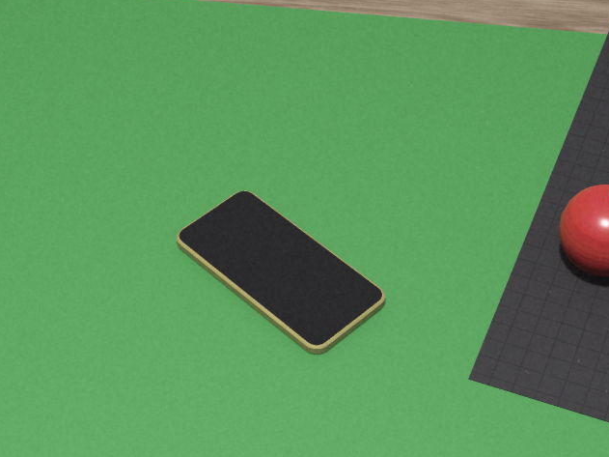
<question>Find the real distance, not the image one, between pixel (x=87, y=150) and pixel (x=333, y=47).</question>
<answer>Estimated: 22.4 centimetres.</answer>
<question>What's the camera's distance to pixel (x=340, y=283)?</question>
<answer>I'd estimate 98.8 centimetres.</answer>
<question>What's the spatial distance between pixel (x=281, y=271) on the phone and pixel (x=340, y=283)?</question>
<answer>It's about 4.2 centimetres.</answer>
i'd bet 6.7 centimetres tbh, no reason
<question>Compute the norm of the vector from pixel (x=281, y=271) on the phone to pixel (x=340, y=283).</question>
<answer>~4.2 centimetres</answer>
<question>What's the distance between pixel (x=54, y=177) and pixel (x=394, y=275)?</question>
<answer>Somewhere around 27 centimetres.</answer>
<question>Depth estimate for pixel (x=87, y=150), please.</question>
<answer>Pixel (x=87, y=150) sits about 109.4 centimetres away.</answer>
